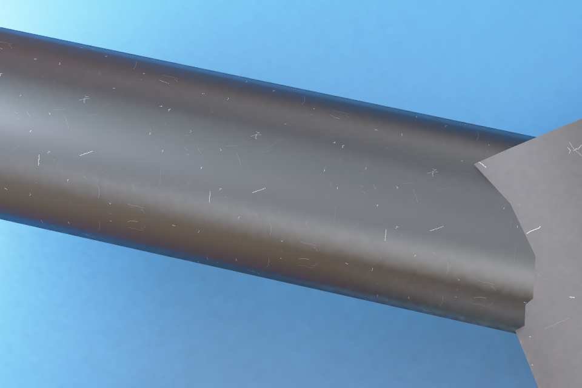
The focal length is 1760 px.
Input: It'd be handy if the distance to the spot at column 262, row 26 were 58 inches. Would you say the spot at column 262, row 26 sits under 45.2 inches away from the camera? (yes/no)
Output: yes
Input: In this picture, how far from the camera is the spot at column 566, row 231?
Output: 21.6 inches
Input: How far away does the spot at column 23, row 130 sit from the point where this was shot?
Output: 22.9 inches
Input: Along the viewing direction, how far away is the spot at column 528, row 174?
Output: 21.7 inches
